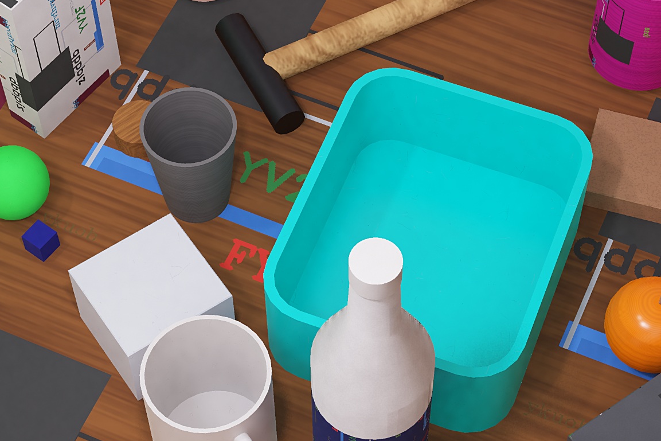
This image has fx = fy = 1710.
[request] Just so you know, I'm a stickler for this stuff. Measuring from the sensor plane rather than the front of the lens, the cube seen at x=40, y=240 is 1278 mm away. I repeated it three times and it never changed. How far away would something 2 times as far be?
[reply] 2556 mm
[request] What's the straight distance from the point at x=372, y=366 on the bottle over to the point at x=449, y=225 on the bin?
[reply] 323 mm
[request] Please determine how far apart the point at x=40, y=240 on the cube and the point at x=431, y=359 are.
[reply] 379 mm
